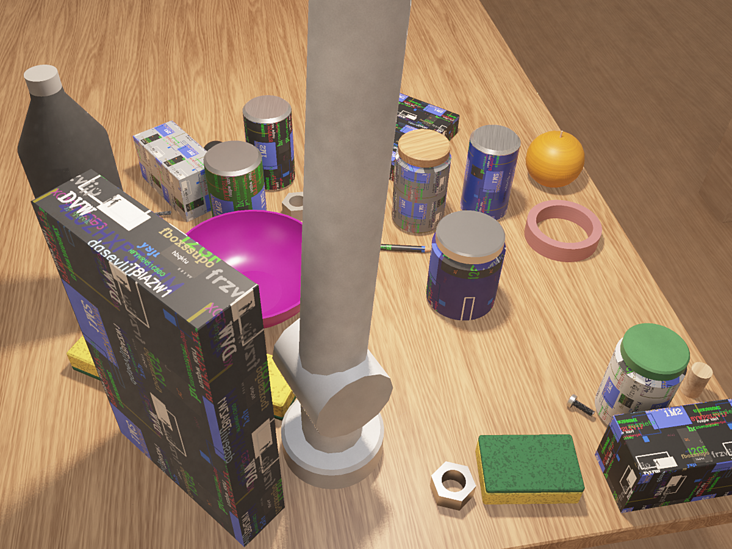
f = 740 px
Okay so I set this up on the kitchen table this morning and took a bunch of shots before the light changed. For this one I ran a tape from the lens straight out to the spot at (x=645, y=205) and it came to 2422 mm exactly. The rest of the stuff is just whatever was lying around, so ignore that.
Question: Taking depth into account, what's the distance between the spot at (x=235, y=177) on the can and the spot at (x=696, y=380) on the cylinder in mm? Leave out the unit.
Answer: 631

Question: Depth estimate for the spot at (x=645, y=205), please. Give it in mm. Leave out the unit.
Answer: 2422

